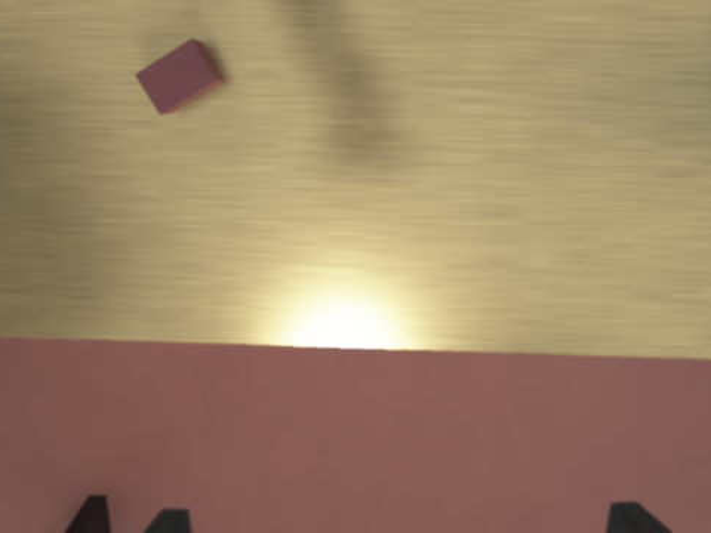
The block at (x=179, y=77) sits 32 centimeters from the camera.
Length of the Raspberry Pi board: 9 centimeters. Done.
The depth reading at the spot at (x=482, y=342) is 39 centimeters.
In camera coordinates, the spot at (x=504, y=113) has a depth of 35 centimeters.
